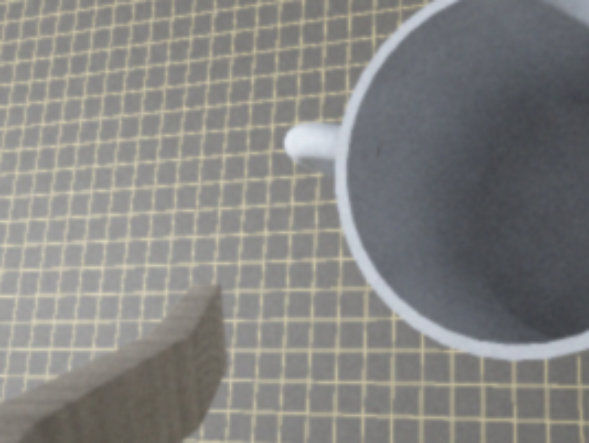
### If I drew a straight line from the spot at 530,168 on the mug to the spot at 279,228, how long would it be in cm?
10.4

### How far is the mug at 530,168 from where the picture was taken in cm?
27.1

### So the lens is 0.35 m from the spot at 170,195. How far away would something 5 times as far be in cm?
175

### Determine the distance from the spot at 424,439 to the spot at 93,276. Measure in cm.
16

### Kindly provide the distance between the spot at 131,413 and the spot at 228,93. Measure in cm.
23.7

